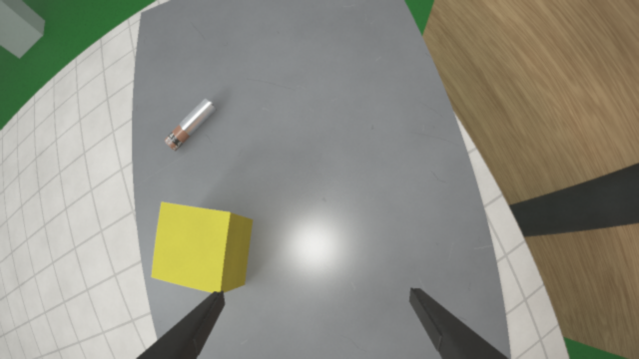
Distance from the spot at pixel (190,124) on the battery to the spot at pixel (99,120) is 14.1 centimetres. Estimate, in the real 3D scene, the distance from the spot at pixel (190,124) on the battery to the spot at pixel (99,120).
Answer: 14.1 centimetres
